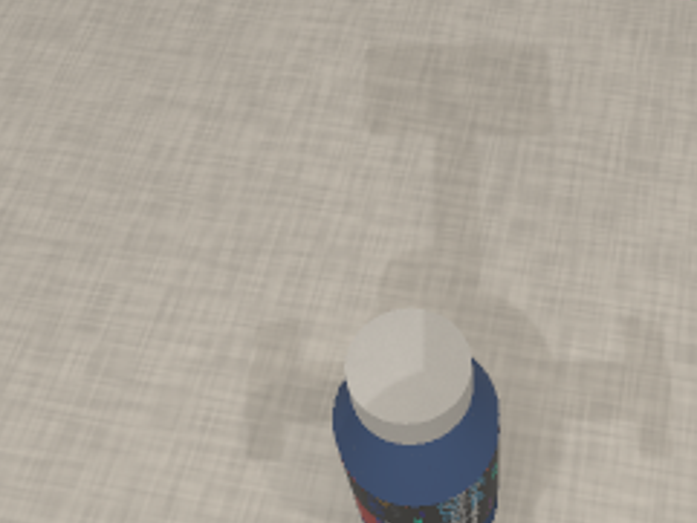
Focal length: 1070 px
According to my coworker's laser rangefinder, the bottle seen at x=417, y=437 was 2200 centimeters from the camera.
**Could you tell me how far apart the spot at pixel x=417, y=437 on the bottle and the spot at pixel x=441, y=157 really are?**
about 17 centimeters

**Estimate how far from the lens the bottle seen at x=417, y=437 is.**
Roughly 25.3 centimeters. The 2200 centimeters figure must have the wrong number or unit.

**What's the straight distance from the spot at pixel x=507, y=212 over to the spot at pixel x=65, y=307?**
about 15.8 centimeters

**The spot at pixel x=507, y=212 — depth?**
about 38.5 centimeters

